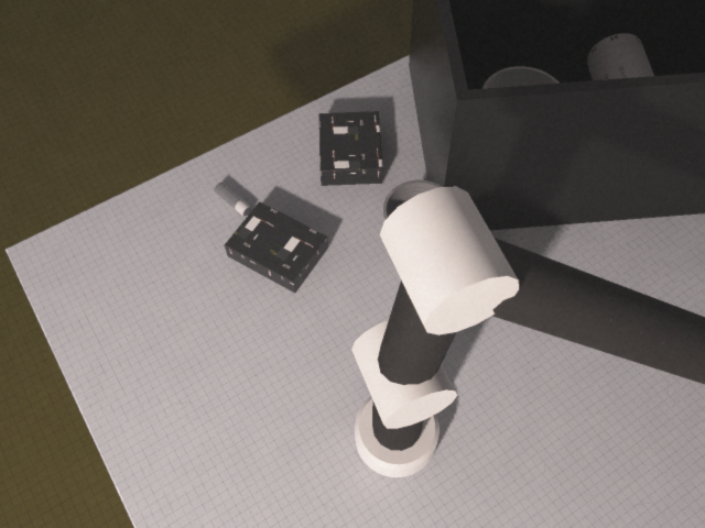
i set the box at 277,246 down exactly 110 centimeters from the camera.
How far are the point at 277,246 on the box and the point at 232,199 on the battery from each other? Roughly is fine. Approx. 12 centimeters.
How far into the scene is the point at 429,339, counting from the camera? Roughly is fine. Approx. 66 centimeters.
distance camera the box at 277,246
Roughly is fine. 110 centimeters.
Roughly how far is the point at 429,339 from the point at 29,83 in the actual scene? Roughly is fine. Approx. 250 centimeters.
